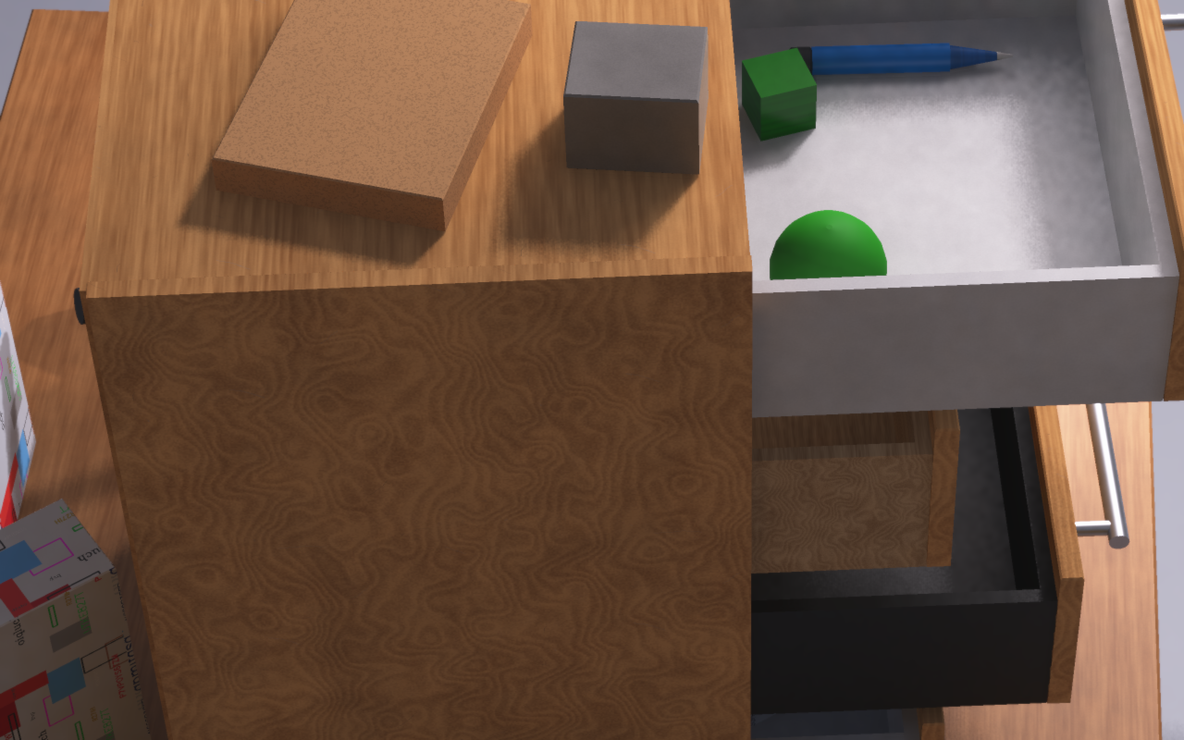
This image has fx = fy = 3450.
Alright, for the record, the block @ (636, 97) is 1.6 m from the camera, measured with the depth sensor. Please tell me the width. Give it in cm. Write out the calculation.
Depth = 160.0 cm (from the question)
Edge pixels: (563, 94), (706, 100)
Size in pixels = √((706 - 563)² + (100 - 94)²) = 143 px
Physical size = depth × size in pixels / focal length = 160.0 × 143 / 3450 = 6.6 cm
